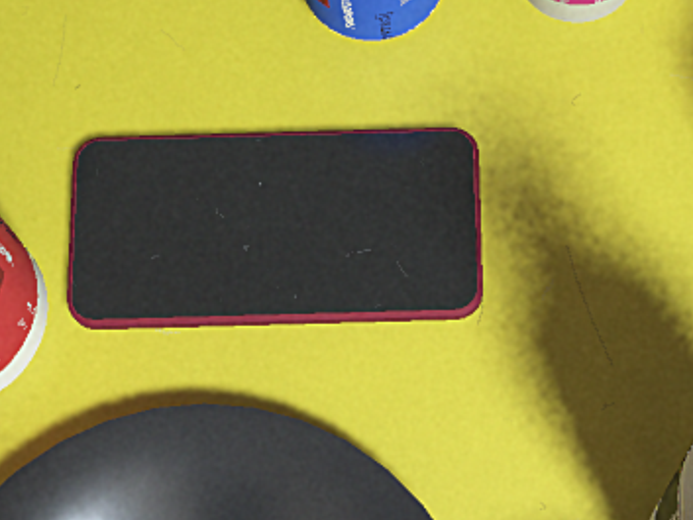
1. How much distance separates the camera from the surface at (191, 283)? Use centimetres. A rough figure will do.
62 cm
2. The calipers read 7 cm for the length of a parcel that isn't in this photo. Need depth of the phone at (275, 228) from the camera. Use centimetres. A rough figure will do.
63 cm
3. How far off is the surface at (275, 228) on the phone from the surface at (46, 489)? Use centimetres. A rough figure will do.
12 cm
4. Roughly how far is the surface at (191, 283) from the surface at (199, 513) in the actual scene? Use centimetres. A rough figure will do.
8 cm
